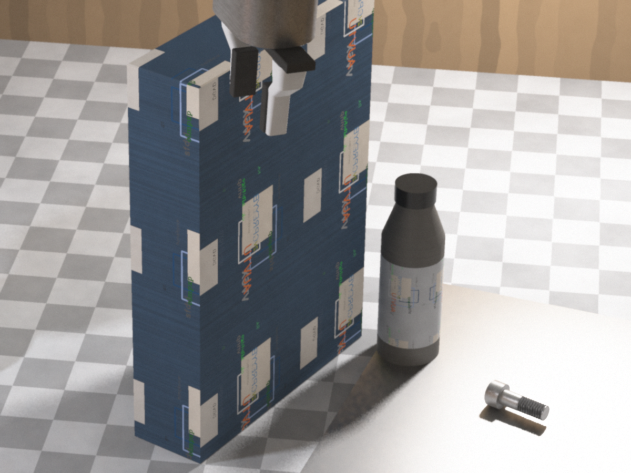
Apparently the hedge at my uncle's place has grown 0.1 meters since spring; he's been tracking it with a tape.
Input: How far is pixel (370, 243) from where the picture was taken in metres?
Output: That's 1.83 meters.
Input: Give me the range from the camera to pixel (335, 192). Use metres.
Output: Depth: 1.61 meters.
